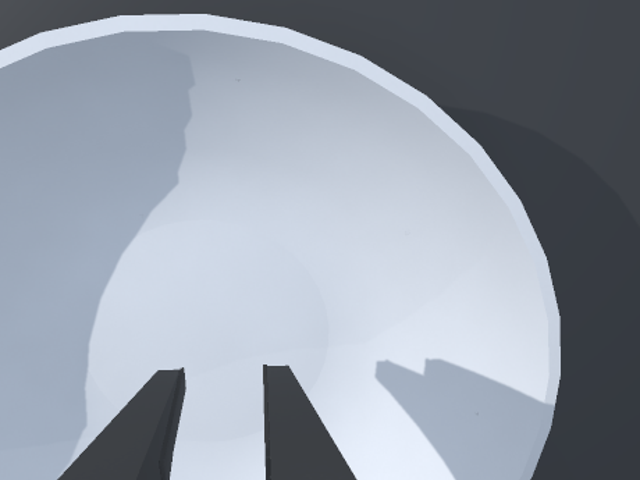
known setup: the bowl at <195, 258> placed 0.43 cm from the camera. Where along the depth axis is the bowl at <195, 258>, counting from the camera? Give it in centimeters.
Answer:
I think there's been a mix-up: it looks like 17.8 cm, not 0.43 cm.
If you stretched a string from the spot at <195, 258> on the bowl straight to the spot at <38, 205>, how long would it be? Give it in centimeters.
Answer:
4.7 cm
